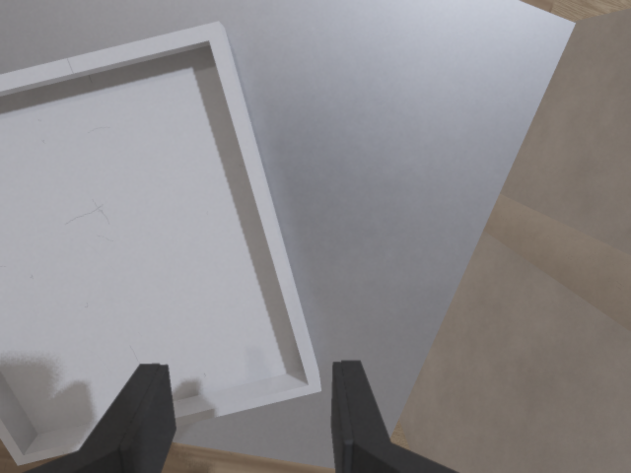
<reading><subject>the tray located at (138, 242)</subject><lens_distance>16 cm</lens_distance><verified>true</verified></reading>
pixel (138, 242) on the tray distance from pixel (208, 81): 6.6 cm
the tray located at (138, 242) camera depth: 16 cm
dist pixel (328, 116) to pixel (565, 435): 39.6 cm
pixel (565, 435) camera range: 38.7 cm
